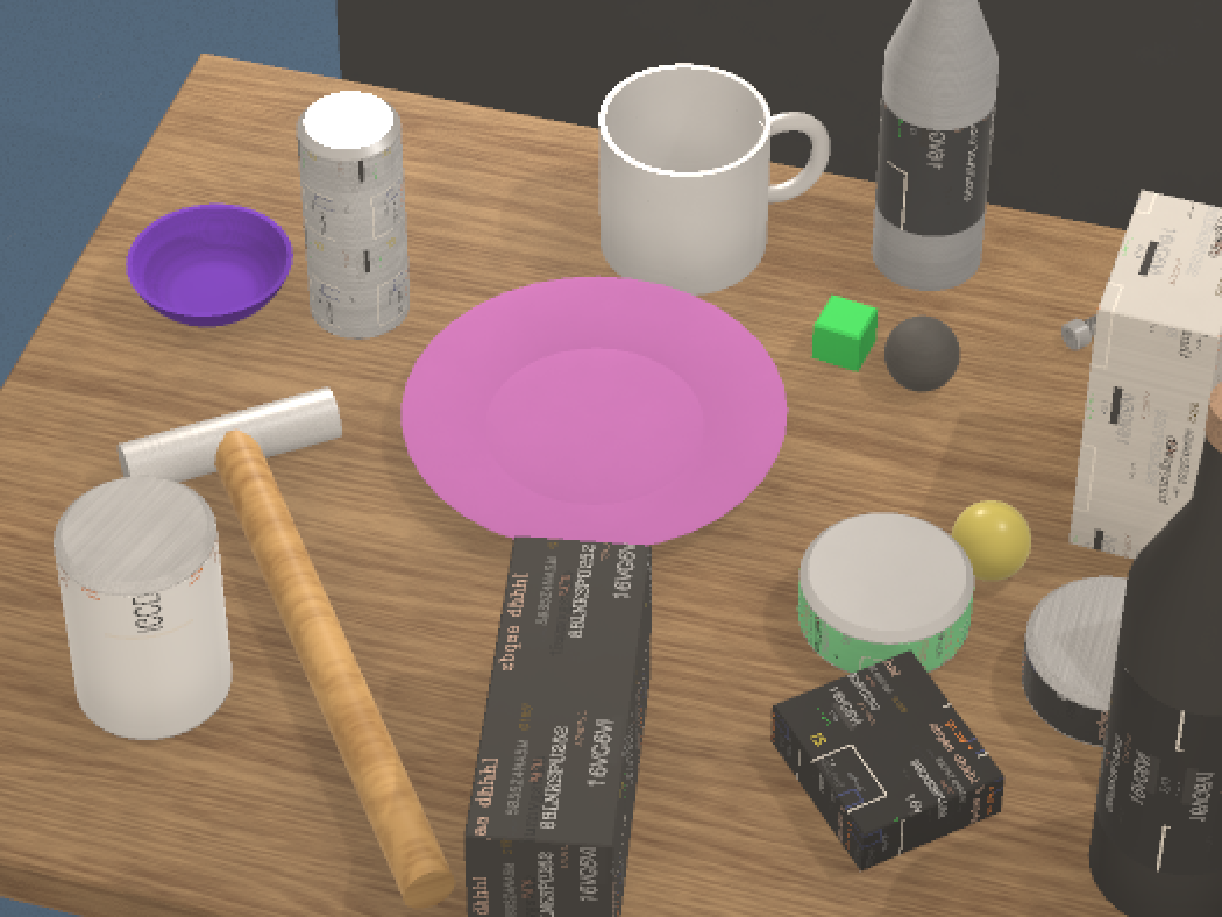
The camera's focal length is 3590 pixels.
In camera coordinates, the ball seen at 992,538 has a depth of 1.76 m.
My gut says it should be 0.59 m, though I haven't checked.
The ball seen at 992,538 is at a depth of 1.76 m.
